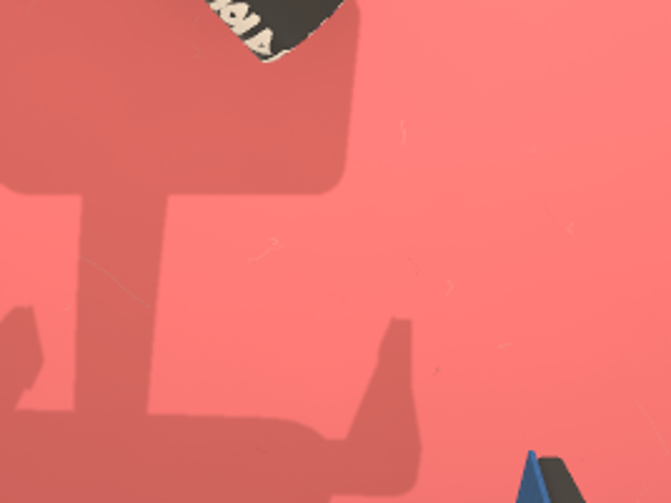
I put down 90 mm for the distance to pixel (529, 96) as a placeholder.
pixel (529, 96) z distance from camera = 162 mm
